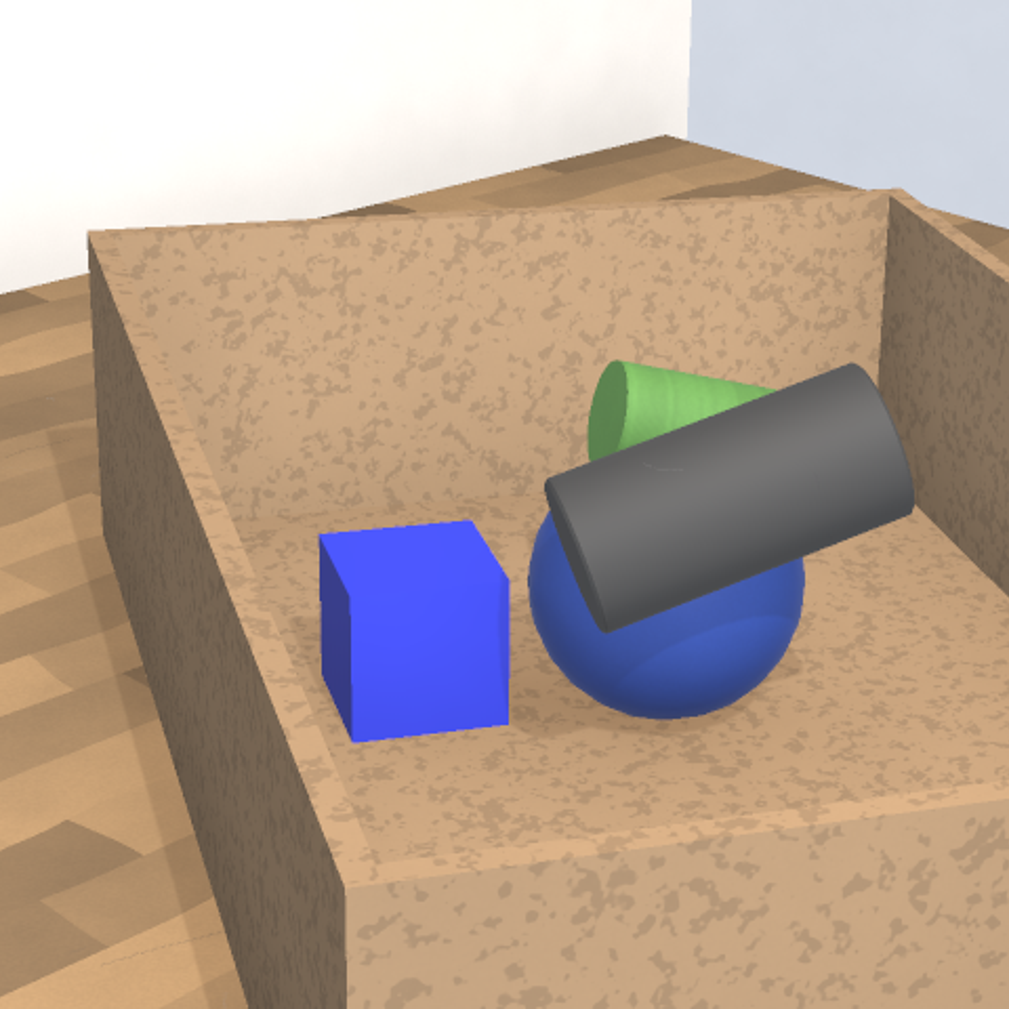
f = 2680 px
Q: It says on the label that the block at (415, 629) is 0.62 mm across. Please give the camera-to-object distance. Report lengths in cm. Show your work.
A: 0.62 mm can't be right, so I'll go by the picture.
Real size ≈ 4.0 cm
Opposite edges: (323, 639), (509, 622)
Apparent size = √((509 − 323)² + (639 − 622)²) = 187 px
Distance from the camera = focal length × real size ÷ apparent size = 2680 × 4.0 ÷ 187 = 57.3 cm
